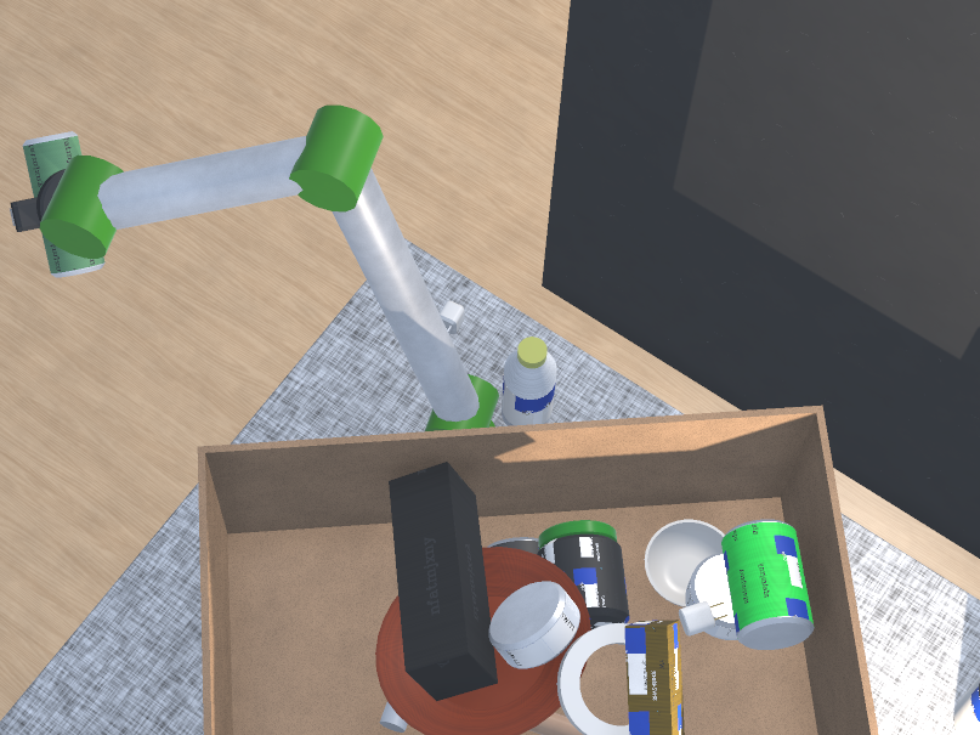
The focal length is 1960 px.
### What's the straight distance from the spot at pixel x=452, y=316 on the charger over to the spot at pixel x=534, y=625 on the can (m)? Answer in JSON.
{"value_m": 0.44}

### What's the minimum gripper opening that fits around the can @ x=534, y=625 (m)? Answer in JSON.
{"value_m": 0.08}

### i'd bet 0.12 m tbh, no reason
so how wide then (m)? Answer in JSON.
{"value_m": 0.08}

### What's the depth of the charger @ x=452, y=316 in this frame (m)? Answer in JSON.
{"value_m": 2.14}

